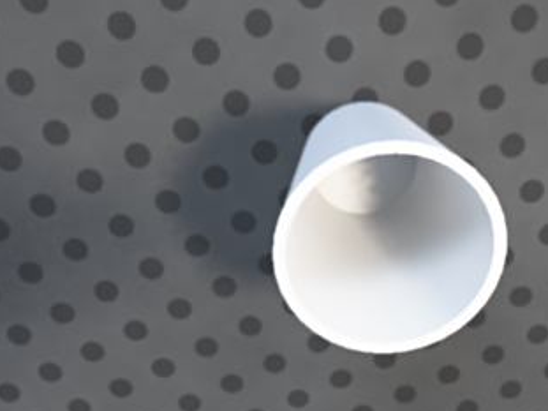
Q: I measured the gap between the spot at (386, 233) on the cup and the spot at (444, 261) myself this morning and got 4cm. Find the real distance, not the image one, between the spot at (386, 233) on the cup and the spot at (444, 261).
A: 4cm
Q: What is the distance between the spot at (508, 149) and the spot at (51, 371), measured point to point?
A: roughly 22.1cm
